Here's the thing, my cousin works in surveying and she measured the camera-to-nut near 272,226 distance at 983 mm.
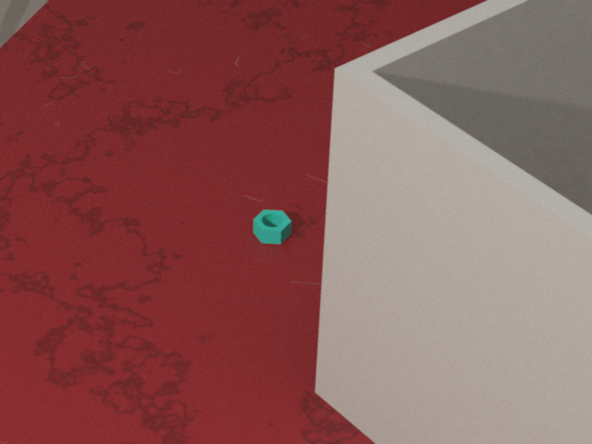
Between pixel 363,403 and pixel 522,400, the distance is 127 mm.
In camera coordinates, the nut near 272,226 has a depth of 983 mm.
